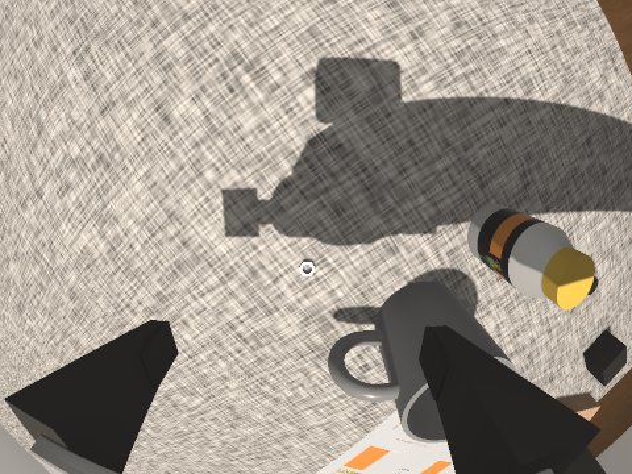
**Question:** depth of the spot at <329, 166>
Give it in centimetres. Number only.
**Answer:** 18

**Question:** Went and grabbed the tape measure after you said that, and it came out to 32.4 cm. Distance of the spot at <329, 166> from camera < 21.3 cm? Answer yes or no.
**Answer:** No

